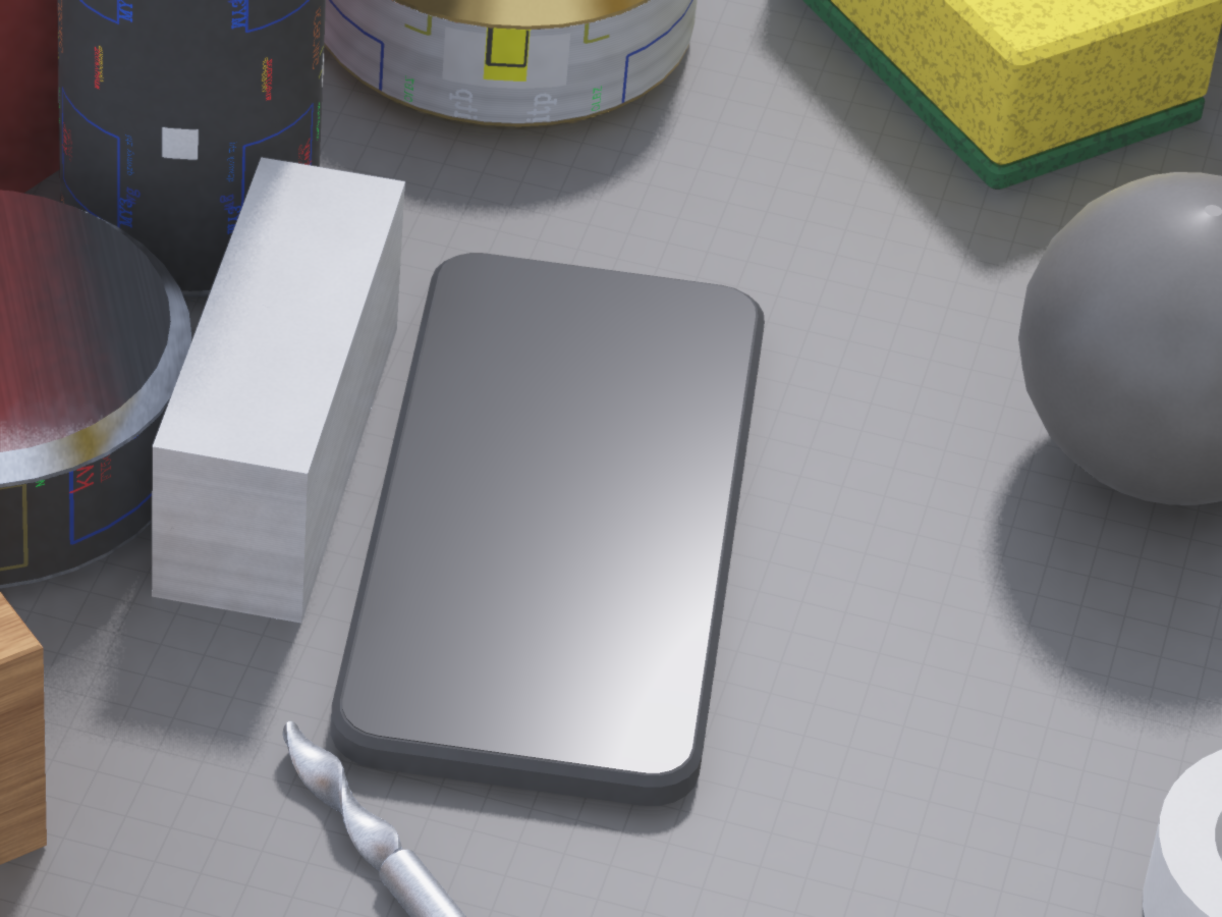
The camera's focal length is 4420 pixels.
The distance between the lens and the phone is 848 millimeters.
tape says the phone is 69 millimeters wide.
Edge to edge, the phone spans 69 millimeters.
